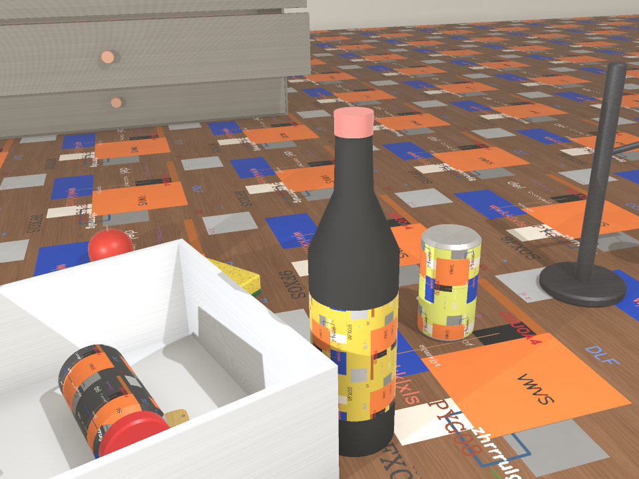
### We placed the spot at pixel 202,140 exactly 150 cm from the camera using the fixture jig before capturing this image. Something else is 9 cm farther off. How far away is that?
159 cm

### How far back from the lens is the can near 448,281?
approximately 67.6 cm

